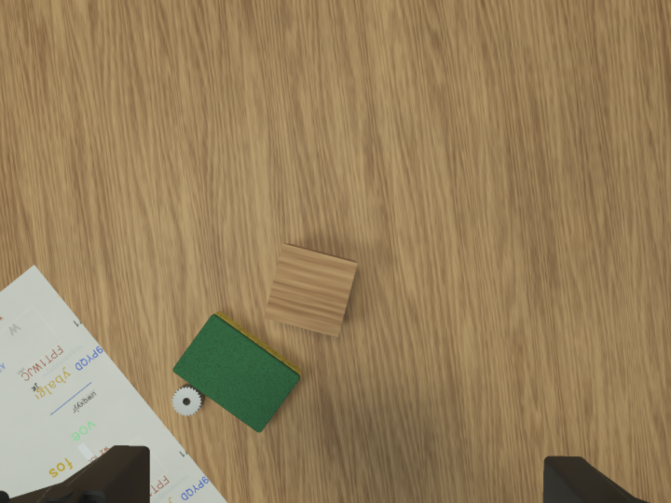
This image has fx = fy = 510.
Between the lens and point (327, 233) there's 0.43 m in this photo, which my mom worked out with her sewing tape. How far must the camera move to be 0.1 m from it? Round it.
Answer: 0.33 m
